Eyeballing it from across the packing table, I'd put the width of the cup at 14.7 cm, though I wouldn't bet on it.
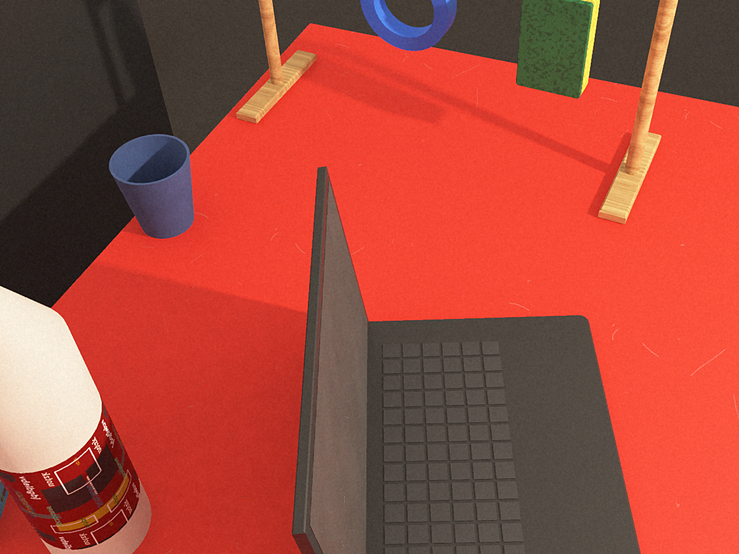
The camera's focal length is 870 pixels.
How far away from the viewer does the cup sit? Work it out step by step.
Physical size ≈ 7.8 cm
Endpoints: (127, 202), (190, 167)
Apparent size = √((190 − 127)² + (202 − 167)²) = 72 px
Depth = focal length × physical size / apparent size = 870 × 7.8 / 72 = 94.2 cm
